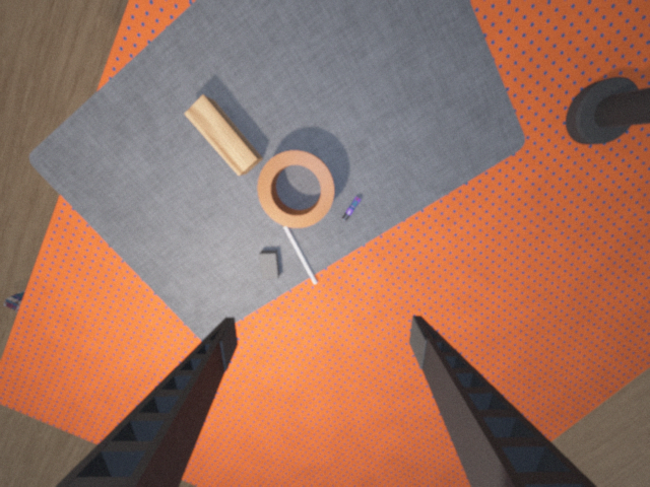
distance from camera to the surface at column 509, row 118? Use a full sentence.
Along the camera's viewing axis, the surface at column 509, row 118 is 412 millimeters out.
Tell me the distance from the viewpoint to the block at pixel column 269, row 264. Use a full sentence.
The distance from the camera to the block at pixel column 269, row 264 is 470 millimeters.
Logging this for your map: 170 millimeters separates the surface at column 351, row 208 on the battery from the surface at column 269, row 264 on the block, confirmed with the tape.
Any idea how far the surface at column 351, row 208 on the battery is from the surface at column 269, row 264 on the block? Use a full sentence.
Measured in 3D, the distance from the surface at column 351, row 208 on the battery to the surface at column 269, row 264 on the block is 170 millimeters.
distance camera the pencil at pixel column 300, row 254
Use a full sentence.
The distance from the camera to the pencil at pixel column 300, row 254 is 471 millimeters.
